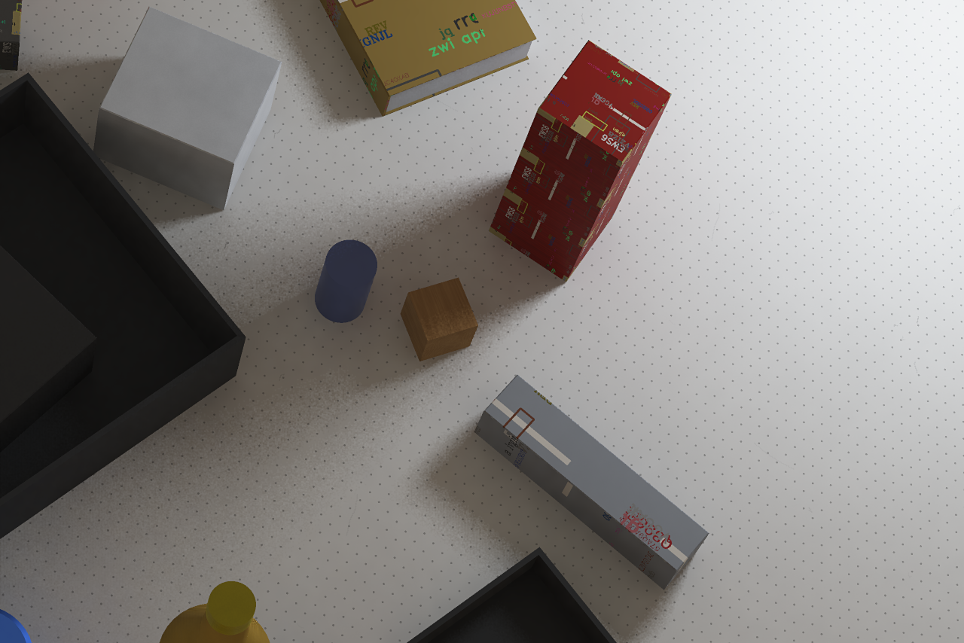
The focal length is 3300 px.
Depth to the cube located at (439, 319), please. 2.45 meters
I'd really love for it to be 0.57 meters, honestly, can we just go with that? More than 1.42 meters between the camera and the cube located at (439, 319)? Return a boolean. true
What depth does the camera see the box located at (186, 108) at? 2.43 meters
